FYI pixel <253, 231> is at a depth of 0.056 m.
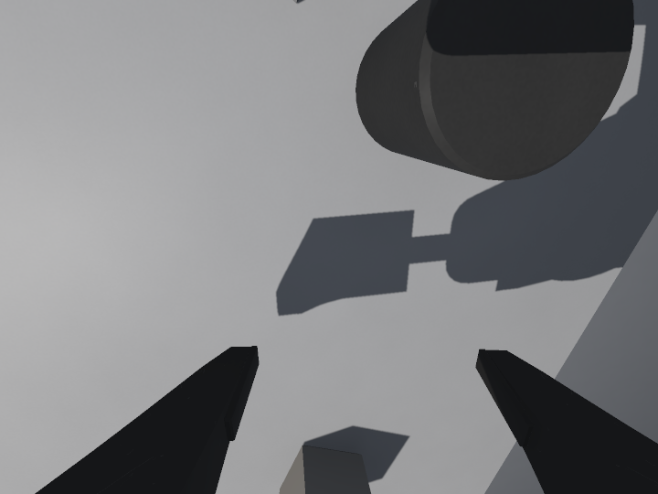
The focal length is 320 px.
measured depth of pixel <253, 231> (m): 0.056
